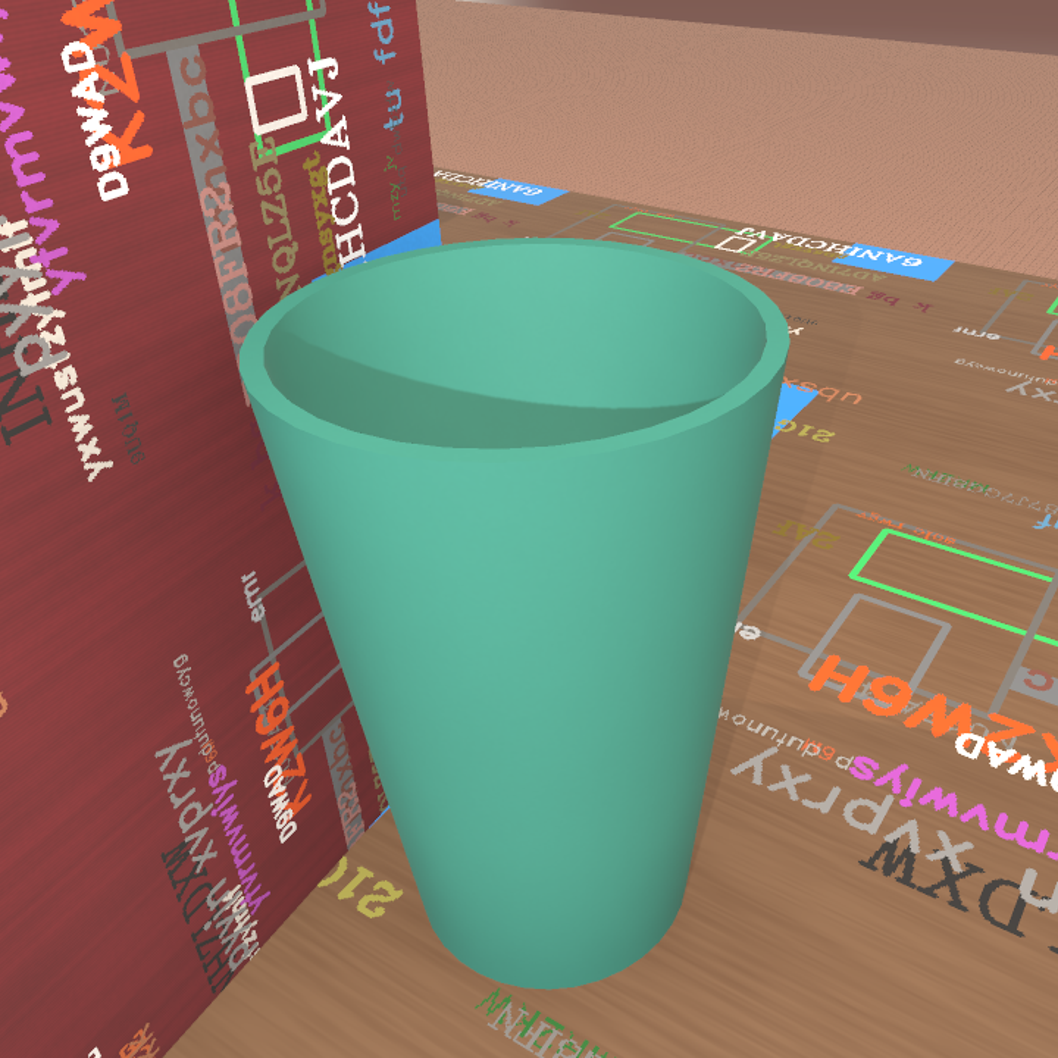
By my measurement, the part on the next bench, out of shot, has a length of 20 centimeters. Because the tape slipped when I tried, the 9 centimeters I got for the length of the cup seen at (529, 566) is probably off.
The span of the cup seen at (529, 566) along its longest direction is 11 centimeters.
